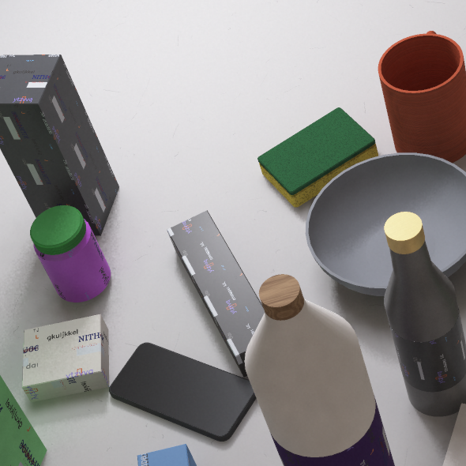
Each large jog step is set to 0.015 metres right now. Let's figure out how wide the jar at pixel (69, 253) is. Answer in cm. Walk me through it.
Distance from the camera ≈ 146.1 cm
Opposite edges: (44, 266), (97, 240)
Size in the image = √((97 - 44)² + (266 - 240)²) = 59 px
Focal length ≈ 1440 px
Real size = distance from the camera × size in the image / focal length = 146.1 × 59 / 1440 = 6.0 cm
